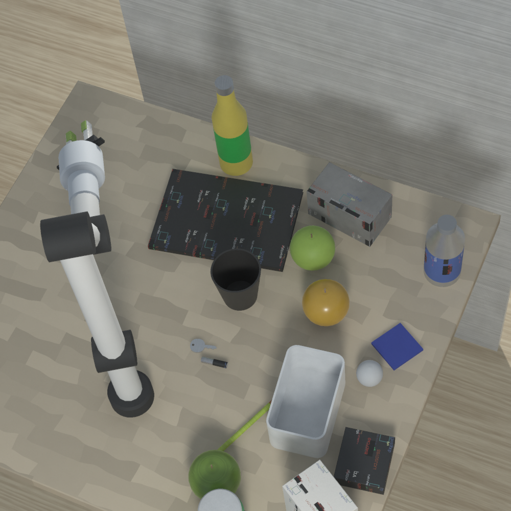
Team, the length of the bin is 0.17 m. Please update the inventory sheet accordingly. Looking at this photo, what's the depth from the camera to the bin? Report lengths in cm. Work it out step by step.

True size ≈ 17.0 cm (your figure)
Edge pixels: (292, 452), (319, 350)
Size in pixels = √((319 − 292)² + (452 − 350)²) = 106 px
Focal length ≈ 1270 px
Depth = focal length × true size ÷ size in pixels = 1270 × 17.0 ÷ 106 = 203.7 cm
